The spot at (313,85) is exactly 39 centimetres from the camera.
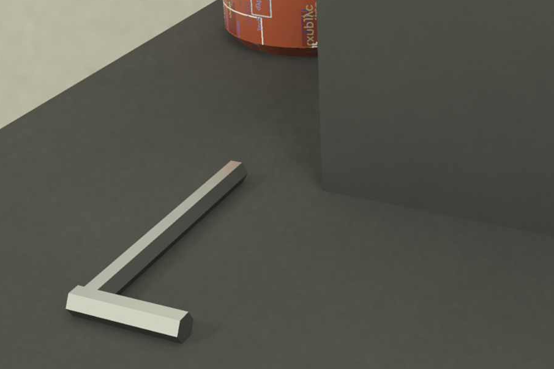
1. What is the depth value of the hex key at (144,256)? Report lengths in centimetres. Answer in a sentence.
In camera coordinates, the hex key at (144,256) has a depth of 26.4 centimetres.
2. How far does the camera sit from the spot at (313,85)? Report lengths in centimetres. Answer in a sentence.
In camera coordinates, the spot at (313,85) has a depth of 39 centimetres.
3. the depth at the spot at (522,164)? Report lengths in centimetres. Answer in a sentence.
Measured from the camera, the spot at (522,164) is 26.9 centimetres away.
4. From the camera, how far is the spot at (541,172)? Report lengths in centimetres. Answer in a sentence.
In camera coordinates, the spot at (541,172) has a depth of 26.7 centimetres.
